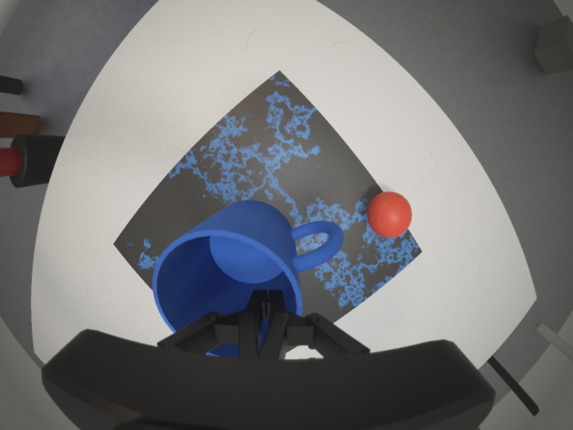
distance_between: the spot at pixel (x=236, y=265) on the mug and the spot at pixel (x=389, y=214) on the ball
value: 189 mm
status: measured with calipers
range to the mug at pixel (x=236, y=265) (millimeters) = 284
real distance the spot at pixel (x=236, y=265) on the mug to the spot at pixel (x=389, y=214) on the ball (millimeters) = 189
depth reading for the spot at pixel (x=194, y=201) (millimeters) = 273
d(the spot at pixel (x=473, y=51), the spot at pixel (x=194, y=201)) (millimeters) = 2200
